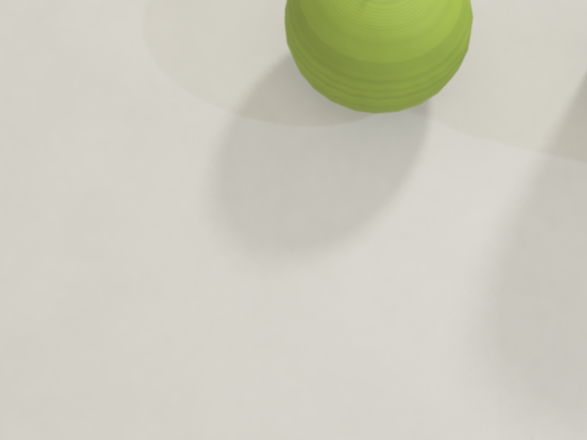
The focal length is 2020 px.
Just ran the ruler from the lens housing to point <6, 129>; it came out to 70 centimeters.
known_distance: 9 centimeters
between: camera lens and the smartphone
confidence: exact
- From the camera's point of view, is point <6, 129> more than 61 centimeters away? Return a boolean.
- true
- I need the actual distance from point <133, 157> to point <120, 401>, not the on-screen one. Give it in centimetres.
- 9 centimeters
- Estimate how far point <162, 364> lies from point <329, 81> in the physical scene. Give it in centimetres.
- 11 centimeters
